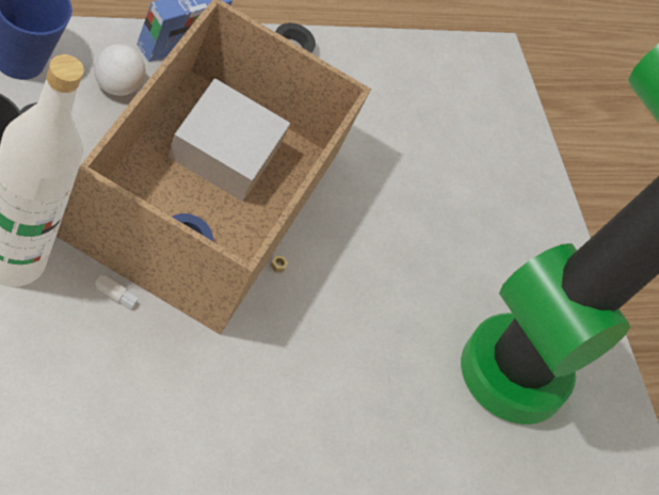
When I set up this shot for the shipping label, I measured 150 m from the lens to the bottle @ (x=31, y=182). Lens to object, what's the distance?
That 150 m doesn't fit this picture. I'd estimate 1.57 m.
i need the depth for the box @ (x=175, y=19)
1.89 m
